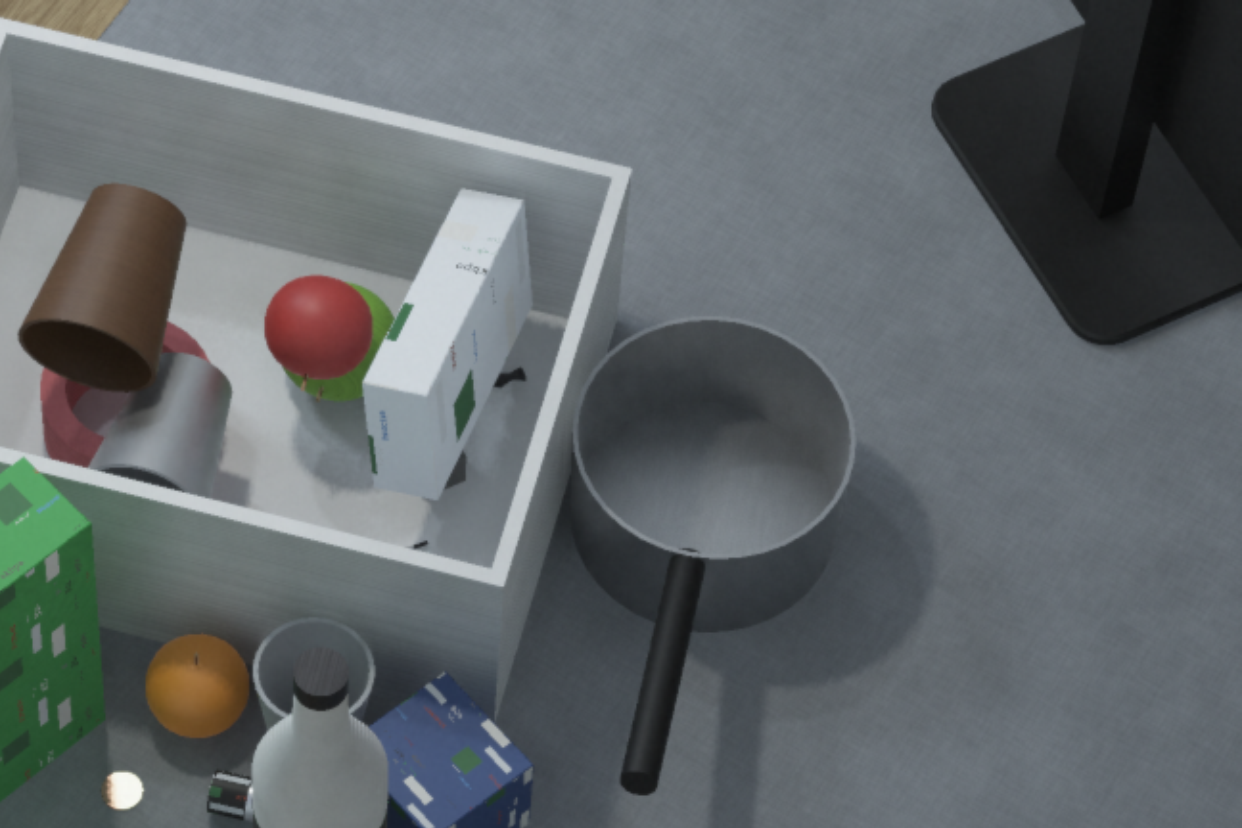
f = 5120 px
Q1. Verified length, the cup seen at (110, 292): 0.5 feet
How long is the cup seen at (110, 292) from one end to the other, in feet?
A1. 0.5

